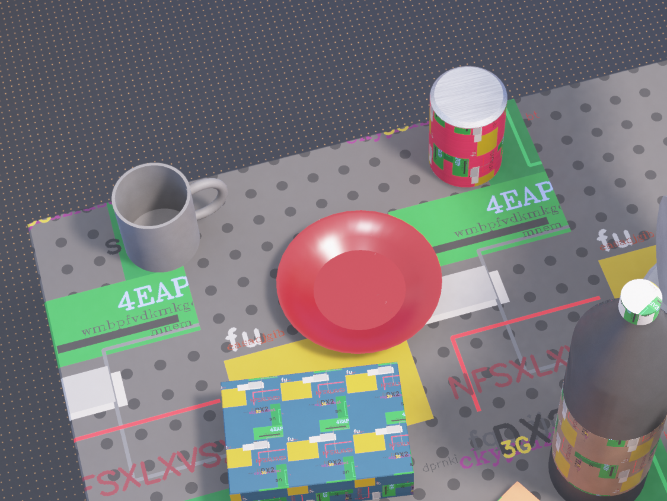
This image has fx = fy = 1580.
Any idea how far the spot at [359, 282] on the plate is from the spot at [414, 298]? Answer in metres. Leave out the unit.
0.06
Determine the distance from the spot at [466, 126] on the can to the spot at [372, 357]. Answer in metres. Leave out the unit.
0.24
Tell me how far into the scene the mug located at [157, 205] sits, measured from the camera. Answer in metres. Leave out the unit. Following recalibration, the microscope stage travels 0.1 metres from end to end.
1.58
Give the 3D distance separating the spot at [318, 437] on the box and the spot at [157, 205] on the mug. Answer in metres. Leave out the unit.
0.32
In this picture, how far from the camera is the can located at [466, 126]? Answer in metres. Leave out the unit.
1.5
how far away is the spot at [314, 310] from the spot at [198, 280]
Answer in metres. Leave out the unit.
0.12
